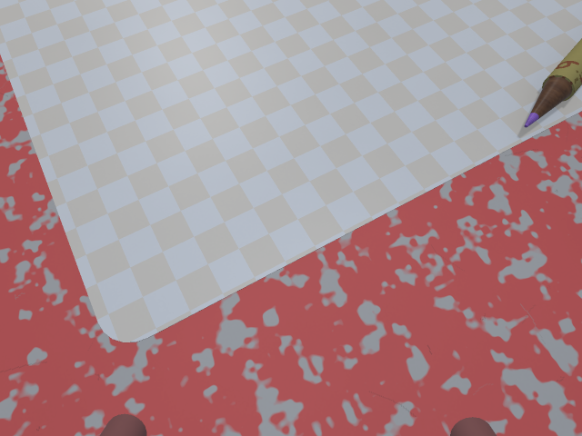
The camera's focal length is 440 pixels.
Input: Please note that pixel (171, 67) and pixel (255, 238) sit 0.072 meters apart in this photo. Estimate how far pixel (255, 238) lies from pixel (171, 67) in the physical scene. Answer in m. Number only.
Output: 0.072
